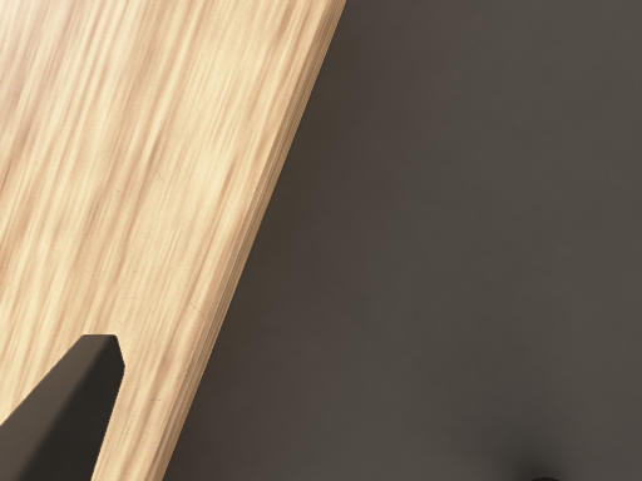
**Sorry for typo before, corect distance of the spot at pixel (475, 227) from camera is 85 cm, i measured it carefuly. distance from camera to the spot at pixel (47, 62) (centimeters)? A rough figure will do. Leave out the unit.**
22

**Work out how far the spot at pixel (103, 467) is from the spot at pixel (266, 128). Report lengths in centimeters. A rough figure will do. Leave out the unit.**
14

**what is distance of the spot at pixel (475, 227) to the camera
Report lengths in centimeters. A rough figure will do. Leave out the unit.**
85

